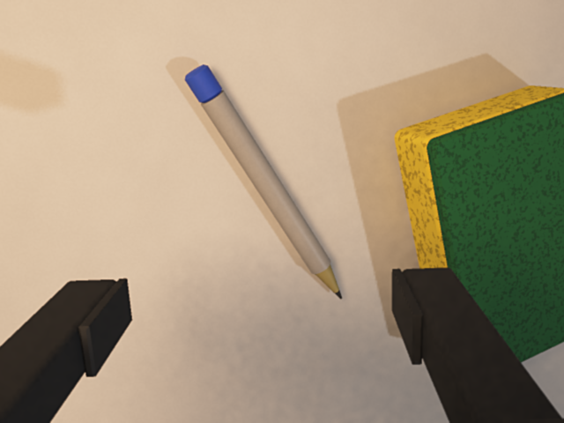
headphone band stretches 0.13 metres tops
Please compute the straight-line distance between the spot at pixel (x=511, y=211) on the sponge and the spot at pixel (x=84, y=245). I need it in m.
The distance from the spot at pixel (x=511, y=211) on the sponge to the spot at pixel (x=84, y=245) is 0.154m.
